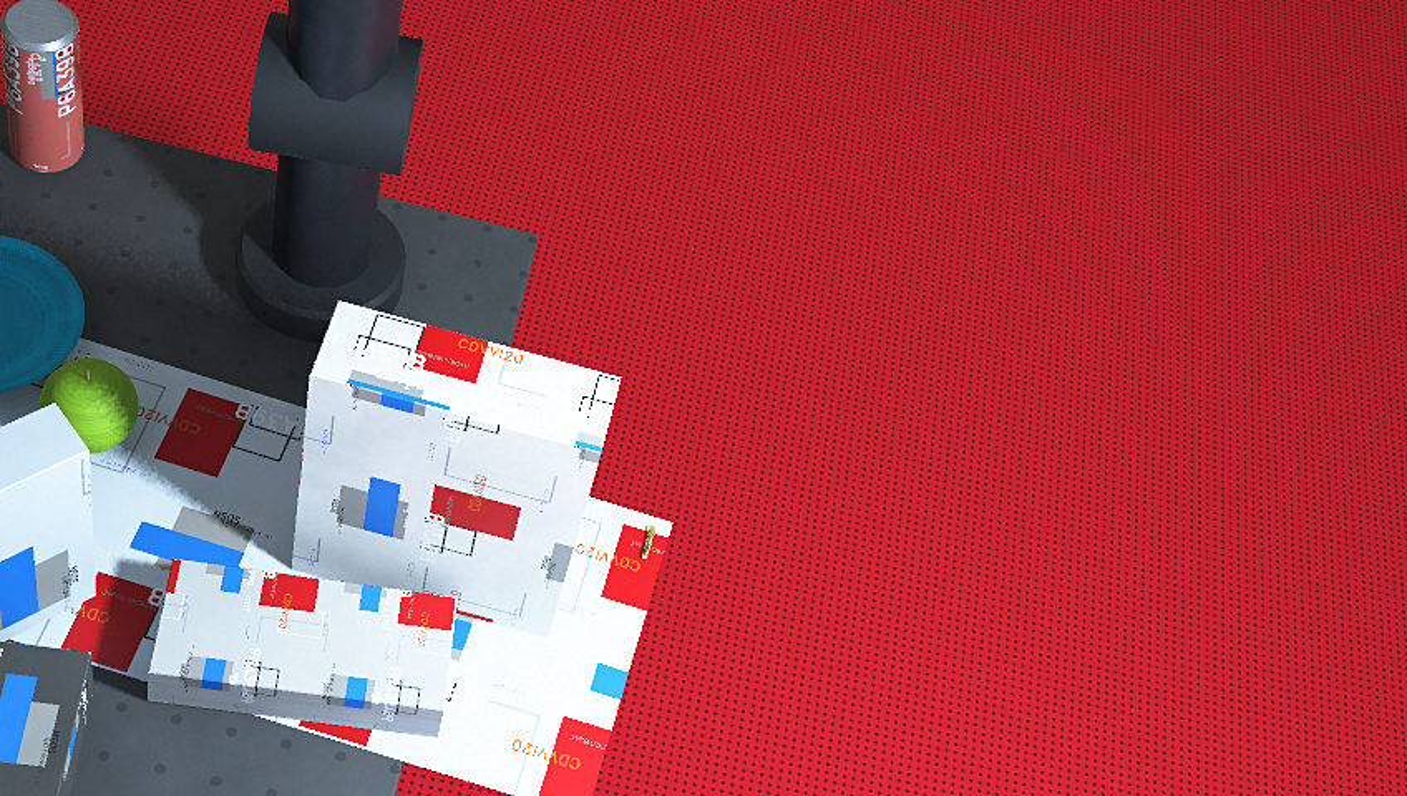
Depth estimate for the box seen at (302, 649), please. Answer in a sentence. The distance from the camera to the box seen at (302, 649) is 1.4 m.
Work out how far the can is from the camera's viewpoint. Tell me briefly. Measured from the camera, the can is 1.5 m away.
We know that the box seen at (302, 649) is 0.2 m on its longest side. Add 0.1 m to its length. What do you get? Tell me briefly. That would be 0.3 m.
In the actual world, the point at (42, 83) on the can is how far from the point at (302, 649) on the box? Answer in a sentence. The point at (42, 83) on the can and the point at (302, 649) on the box are 0.5 m apart.
